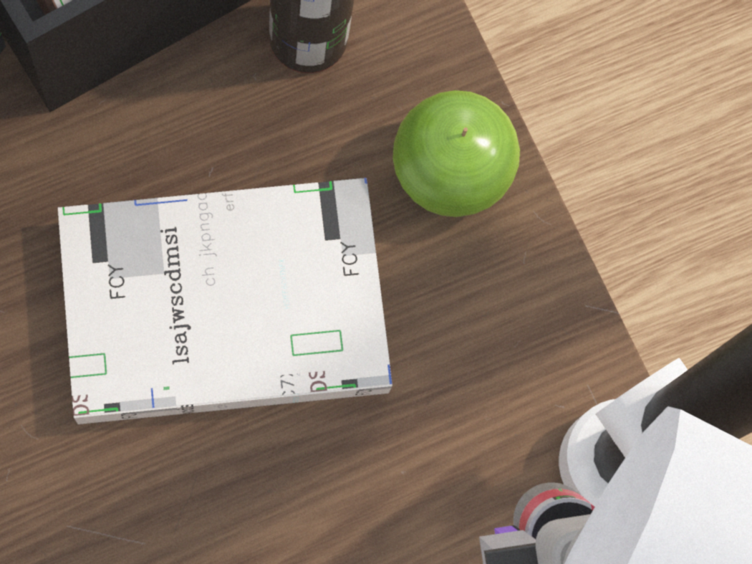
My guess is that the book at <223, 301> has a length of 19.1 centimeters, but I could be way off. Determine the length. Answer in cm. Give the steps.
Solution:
Distance ≈ 102.8 cm
Opposite edges: (66, 316), (378, 284)
Size in the image = √((378 - 66)² + (316 - 284)²) = 314 px
Focal length ≈ 1630 px
True size = distance · size in the image / focal length = 102.8 · 314 / 1630 = 19.8 cm
